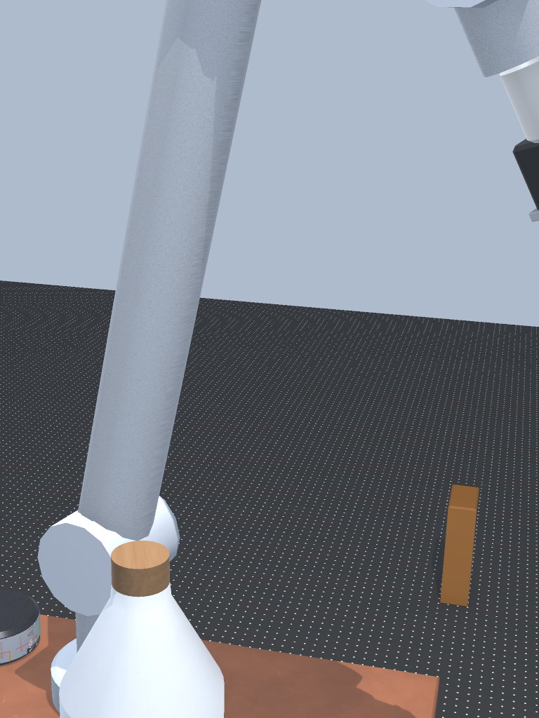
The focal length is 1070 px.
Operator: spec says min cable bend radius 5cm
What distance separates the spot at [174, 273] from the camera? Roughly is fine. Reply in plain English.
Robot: The camera is 76cm from the spot at [174, 273].
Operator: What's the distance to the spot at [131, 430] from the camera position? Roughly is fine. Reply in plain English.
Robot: 82cm.
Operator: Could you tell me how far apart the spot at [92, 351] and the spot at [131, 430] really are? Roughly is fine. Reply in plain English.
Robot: I'd say 381cm.
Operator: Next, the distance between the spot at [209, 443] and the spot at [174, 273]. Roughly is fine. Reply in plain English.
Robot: They're about 291cm apart.
